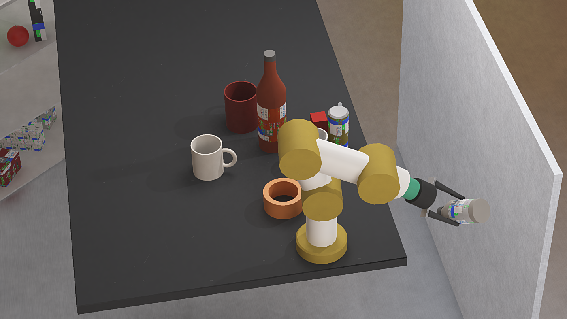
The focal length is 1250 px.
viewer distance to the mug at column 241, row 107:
332cm.
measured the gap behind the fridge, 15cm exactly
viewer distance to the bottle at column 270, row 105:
321cm.
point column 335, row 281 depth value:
408cm.
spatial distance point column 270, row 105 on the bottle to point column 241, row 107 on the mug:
14cm.
